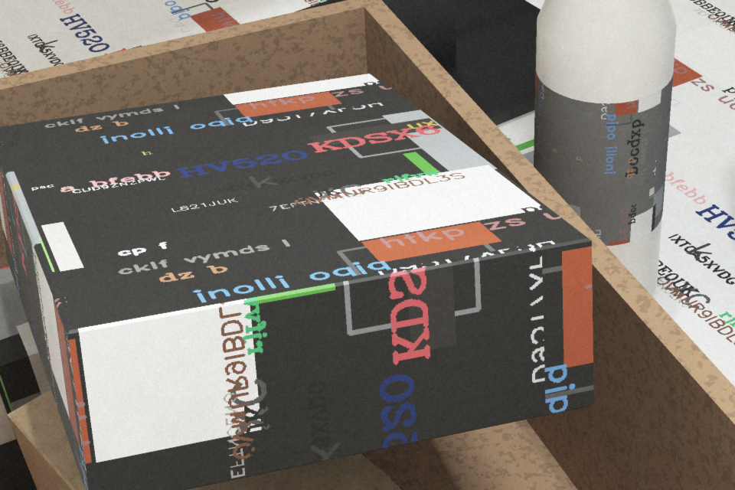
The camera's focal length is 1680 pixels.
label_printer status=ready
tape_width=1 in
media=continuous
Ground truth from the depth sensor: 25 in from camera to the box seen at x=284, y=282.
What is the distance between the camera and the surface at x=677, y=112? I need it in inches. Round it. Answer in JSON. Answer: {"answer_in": 47}
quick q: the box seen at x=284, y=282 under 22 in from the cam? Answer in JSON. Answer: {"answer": false}
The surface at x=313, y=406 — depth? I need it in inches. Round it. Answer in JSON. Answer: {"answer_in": 25}
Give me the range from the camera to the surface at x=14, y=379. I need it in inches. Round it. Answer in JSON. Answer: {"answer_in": 33}
